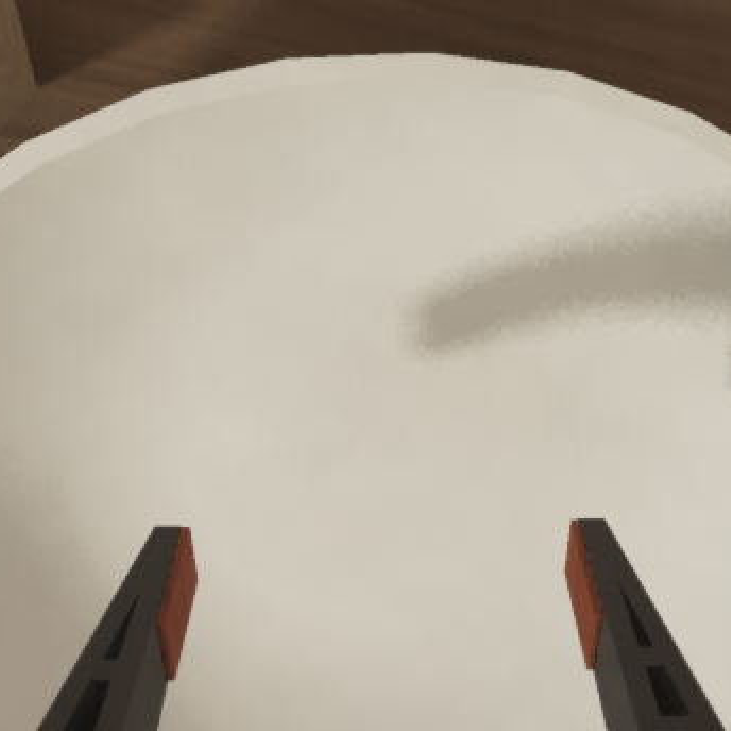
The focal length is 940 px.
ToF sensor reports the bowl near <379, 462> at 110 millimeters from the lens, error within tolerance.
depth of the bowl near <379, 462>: 110 millimeters
